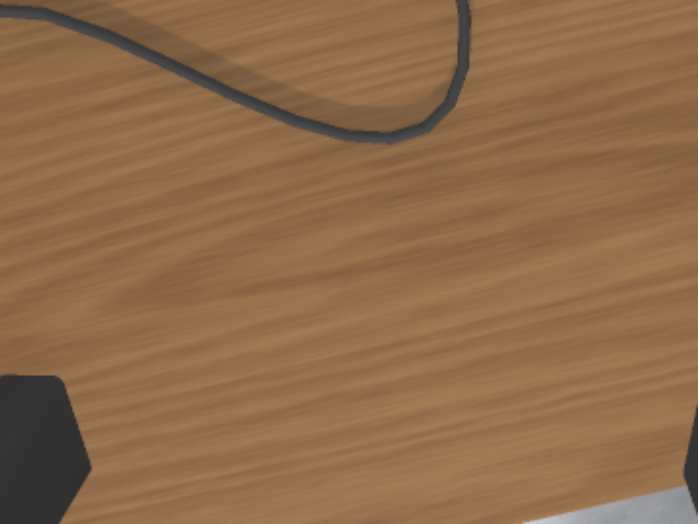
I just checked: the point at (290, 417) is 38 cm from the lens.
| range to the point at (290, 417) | 38 cm |
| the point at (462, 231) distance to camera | 35 cm |
